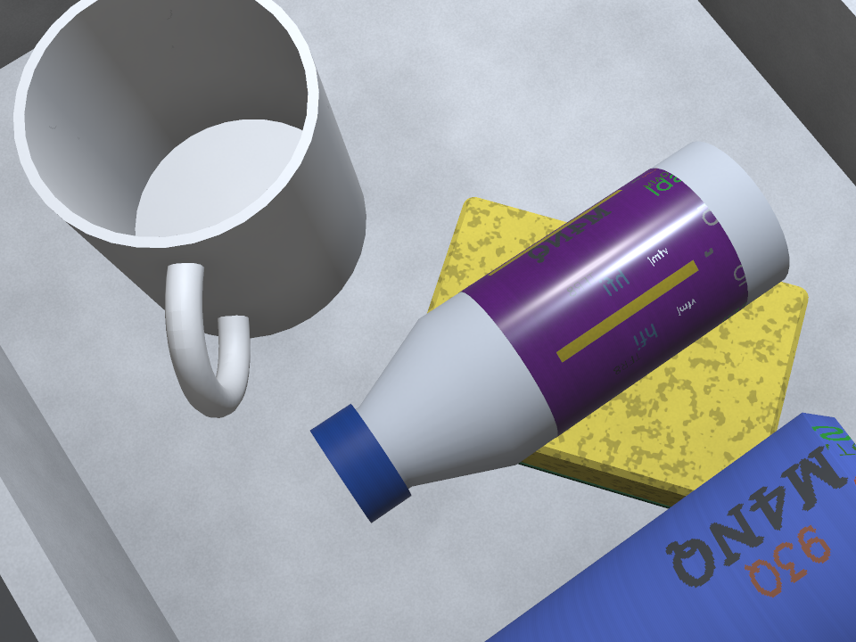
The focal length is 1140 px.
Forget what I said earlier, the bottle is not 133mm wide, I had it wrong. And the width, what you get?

around 46mm

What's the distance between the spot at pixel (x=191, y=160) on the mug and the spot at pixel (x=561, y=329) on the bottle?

around 177mm

